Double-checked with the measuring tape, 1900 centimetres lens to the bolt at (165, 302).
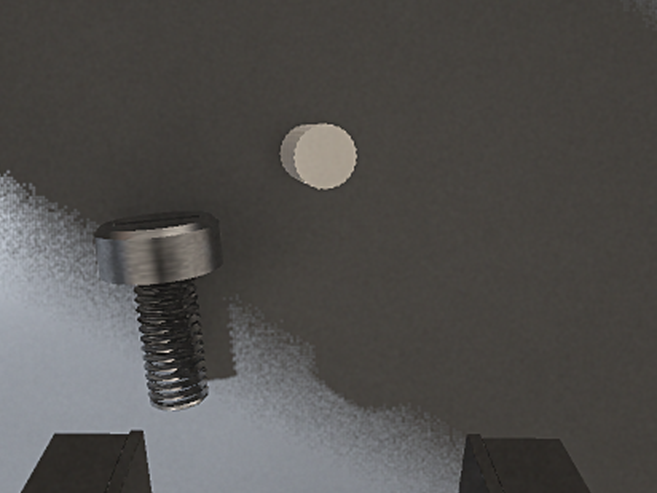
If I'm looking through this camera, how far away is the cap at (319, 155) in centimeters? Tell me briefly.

Maybe 17.7 centimetres.

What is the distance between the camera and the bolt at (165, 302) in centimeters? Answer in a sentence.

I think there's been a mix-up: it looks like 17.6 centimetres, not 1900 centimetres.

